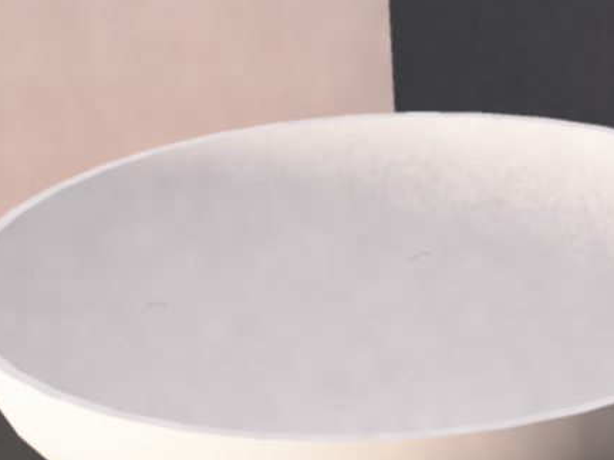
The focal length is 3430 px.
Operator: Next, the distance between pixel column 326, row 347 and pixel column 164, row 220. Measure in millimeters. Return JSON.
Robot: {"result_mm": 46}
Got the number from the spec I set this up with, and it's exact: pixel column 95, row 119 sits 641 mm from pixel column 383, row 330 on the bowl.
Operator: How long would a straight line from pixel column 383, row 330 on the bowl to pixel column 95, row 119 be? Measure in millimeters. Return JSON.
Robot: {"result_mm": 641}
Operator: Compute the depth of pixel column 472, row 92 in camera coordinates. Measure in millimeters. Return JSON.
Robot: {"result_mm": 4379}
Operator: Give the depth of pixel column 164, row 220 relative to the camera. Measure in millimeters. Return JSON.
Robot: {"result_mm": 776}
